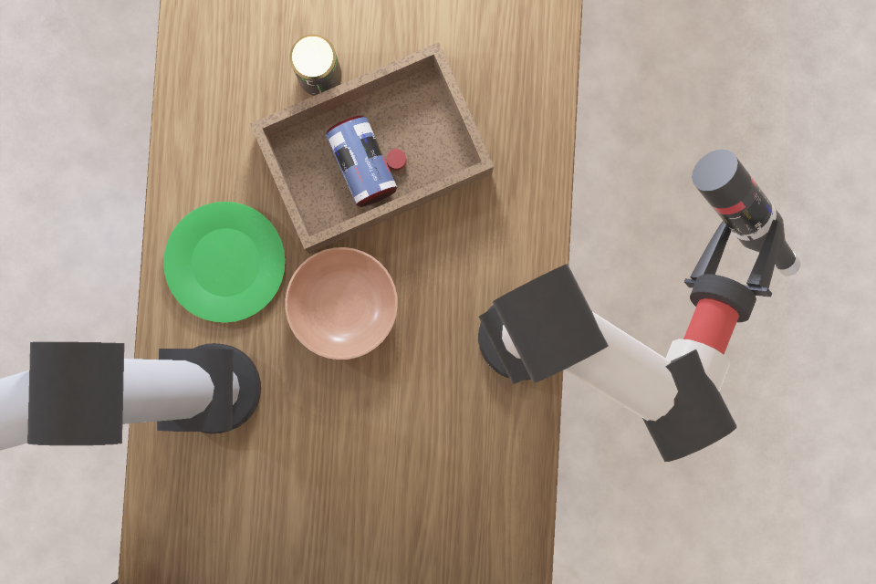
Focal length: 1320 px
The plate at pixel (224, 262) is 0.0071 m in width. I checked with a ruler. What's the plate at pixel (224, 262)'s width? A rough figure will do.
It looks closer to 0.2 m, so I'd double-check that 0.0071 m.
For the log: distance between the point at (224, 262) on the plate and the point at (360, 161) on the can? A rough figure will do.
0.3 m
